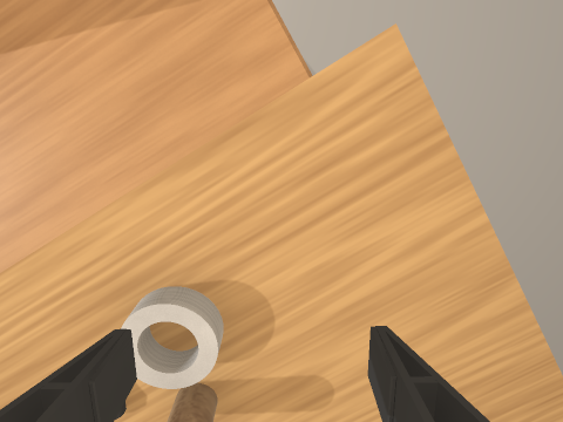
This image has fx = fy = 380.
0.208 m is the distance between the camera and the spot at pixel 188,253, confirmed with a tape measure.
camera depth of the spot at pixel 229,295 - 0.215 m
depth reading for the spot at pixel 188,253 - 0.208 m
